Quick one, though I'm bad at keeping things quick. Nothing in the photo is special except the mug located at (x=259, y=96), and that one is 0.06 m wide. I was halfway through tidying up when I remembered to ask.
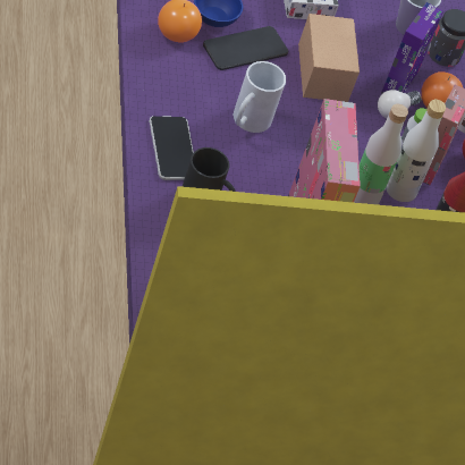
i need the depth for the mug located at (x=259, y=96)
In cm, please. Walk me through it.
True size = 6.0 cm (given)
Endpoints: (240, 90), (277, 102)
Size in the image = √((277 - 240)² + (102 - 90)²) = 39 px
Focal length ≈ 2110 px
Distance = focal length × true size / size in the image = 2110 × 6.0 / 39 = 324.6 cm
